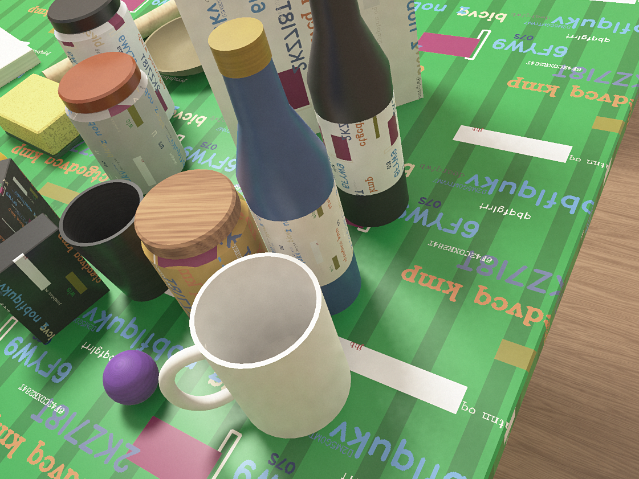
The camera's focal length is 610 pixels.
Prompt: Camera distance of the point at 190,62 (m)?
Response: 0.741 m

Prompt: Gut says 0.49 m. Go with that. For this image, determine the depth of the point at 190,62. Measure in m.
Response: 0.741 m

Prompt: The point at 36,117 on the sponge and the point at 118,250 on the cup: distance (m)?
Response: 0.294 m

